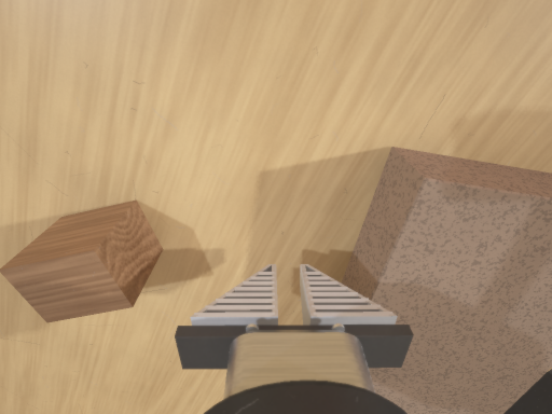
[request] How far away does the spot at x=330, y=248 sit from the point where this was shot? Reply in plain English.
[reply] The camera sees the spot at x=330, y=248 at a depth of 19.7 cm.
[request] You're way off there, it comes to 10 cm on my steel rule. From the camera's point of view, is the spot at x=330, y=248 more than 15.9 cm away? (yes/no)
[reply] no
